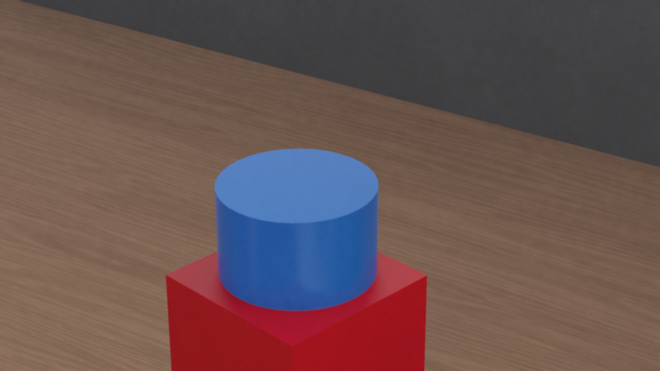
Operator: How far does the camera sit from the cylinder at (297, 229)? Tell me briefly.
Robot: About 37 centimetres from the camera.
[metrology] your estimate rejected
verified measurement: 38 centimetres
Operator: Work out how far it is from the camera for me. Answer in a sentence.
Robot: That's given as 38 centimetres.
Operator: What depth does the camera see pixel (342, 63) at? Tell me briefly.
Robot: 102.2 centimetres from the camera.
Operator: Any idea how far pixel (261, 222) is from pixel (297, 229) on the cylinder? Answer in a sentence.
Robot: It comes to 0.9 centimetres.
